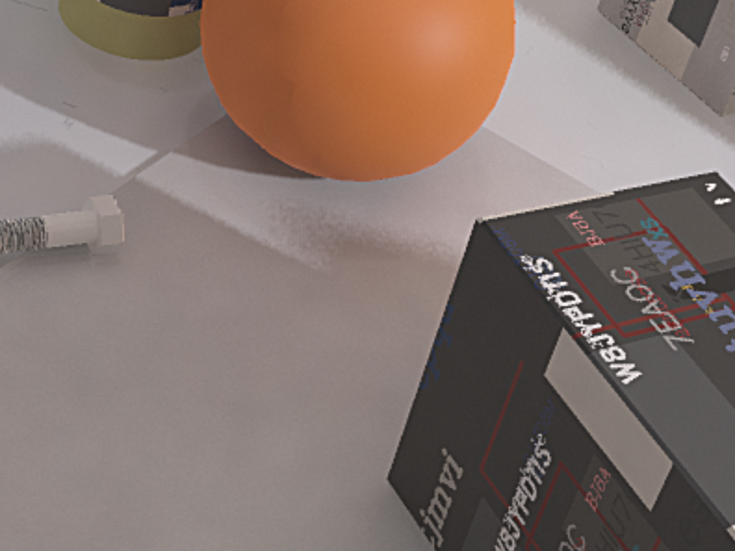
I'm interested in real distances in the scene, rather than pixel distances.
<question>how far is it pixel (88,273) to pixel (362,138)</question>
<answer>roughly 7.4 cm</answer>
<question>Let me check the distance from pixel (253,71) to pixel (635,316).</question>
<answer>roughly 14.2 cm</answer>
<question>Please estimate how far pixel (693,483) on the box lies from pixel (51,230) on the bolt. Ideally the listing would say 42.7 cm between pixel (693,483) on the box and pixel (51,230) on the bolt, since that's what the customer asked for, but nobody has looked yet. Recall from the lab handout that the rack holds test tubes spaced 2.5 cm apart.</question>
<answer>roughly 18.4 cm</answer>
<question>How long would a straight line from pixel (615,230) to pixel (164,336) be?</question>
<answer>roughly 11.9 cm</answer>
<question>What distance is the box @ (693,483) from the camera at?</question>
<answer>roughly 34.5 cm</answer>
